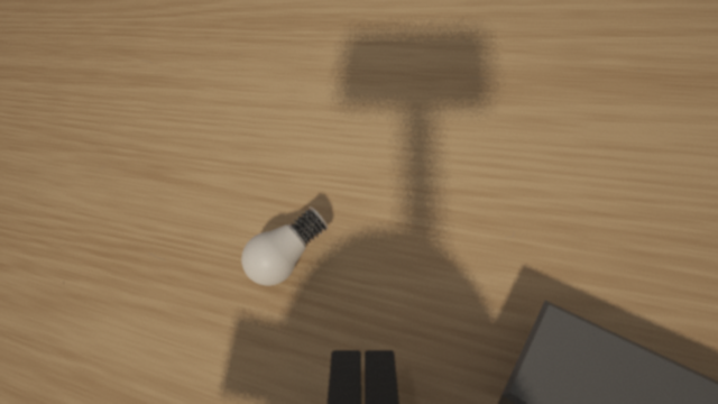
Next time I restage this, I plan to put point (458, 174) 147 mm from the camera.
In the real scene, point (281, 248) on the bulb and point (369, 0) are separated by 175 mm, point to point.
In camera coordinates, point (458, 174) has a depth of 178 mm.
